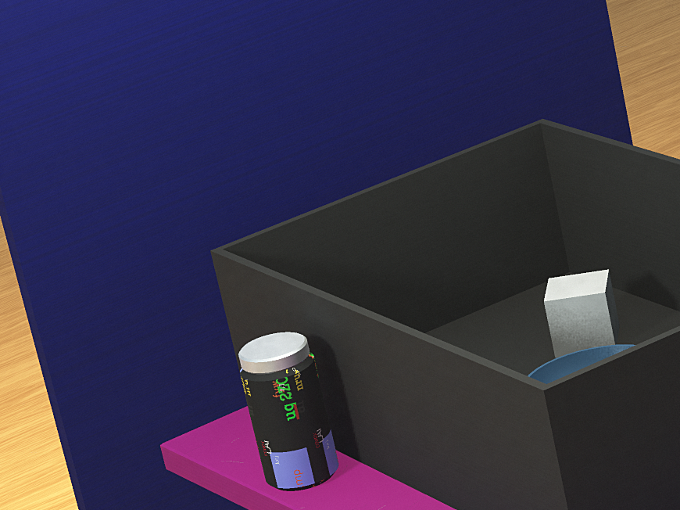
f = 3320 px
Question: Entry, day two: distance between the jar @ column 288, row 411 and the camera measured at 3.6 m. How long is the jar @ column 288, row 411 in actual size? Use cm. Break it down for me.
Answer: Distance ≈ 360.0 cm (from the question)
Endpoints: (270, 335), (305, 488)
Span in pixels = √((305 - 270)² + (488 - 335)²) = 157 px
True span = distance × span in pixels / focal length = 360.0 × 157 / 3320 = 17.0 cm
